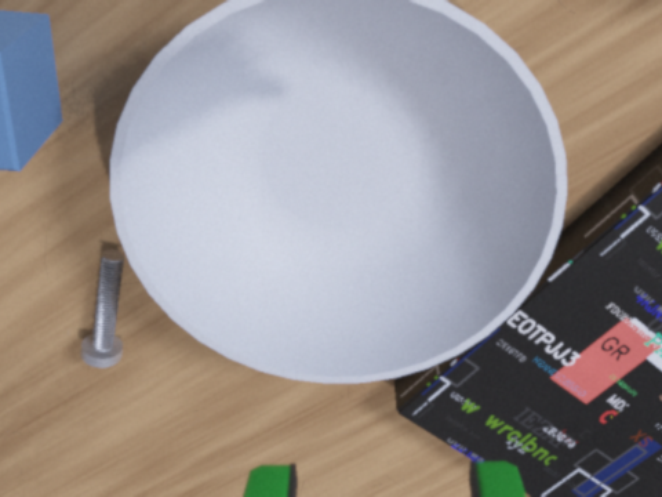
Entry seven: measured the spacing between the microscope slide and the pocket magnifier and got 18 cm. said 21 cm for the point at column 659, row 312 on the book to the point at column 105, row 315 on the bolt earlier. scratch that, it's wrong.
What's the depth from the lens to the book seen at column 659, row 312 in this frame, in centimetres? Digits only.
27

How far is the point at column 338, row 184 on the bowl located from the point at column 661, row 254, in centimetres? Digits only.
11.5

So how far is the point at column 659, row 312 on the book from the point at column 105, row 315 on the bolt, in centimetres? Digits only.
20.5

